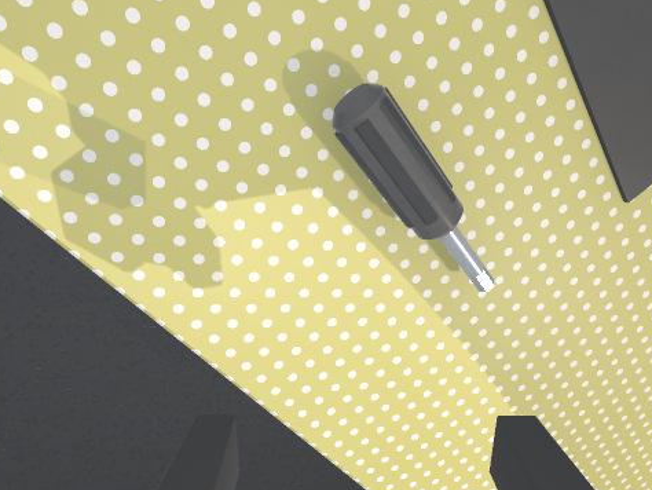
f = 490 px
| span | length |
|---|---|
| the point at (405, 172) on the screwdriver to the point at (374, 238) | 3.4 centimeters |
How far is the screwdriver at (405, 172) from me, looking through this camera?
approximately 14.6 centimeters

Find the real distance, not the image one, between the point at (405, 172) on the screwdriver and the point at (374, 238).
3.4 centimeters

